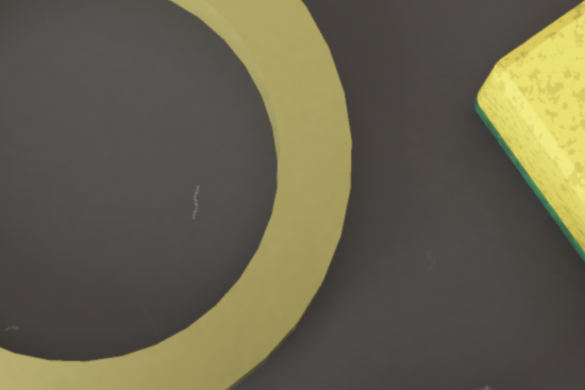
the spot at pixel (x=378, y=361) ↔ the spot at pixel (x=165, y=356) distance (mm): 47
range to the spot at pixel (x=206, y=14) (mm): 486
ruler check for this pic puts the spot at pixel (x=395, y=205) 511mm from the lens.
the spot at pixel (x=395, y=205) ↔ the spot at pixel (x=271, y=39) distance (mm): 46
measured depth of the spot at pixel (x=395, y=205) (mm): 511
